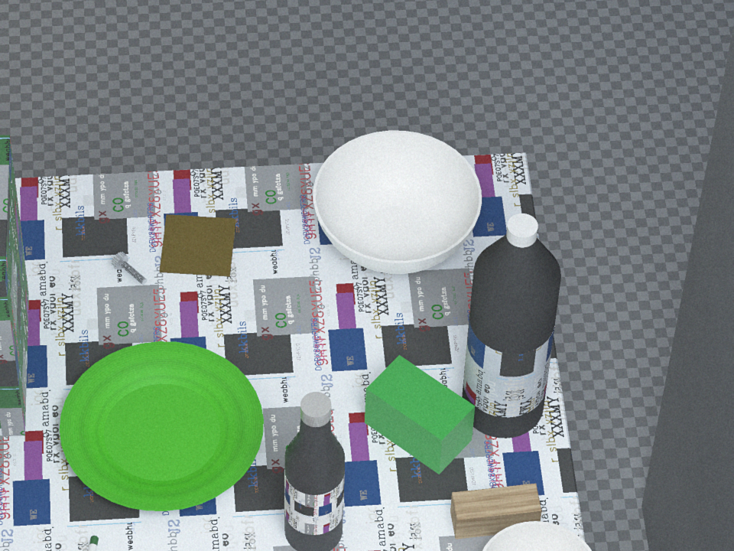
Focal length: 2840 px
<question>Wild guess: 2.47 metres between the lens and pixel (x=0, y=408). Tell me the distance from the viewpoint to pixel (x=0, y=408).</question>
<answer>2.95 metres</answer>
